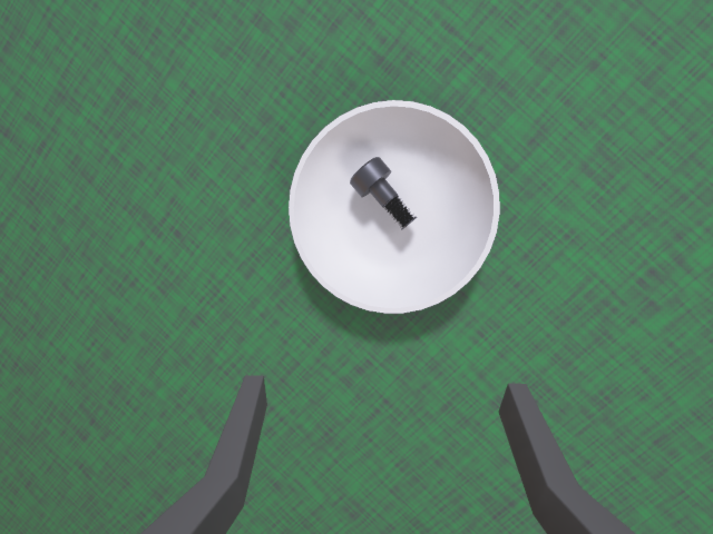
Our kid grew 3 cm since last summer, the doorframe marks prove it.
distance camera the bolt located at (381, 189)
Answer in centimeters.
approx. 23.5 cm
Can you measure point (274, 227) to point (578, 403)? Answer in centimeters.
approx. 21.7 cm
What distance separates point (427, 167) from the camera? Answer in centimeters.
approx. 24.5 cm
